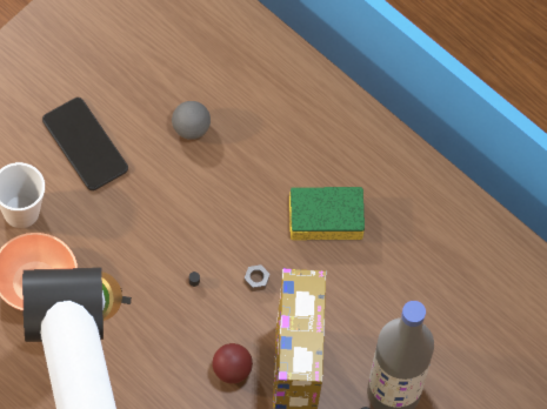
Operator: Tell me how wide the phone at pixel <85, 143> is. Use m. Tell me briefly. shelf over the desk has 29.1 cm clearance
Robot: Somewhere near 0.07 m.
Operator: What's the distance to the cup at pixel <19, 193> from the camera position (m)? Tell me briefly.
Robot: 3.73 m from the camera.
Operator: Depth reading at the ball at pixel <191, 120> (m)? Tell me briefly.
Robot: Around 3.73 m.
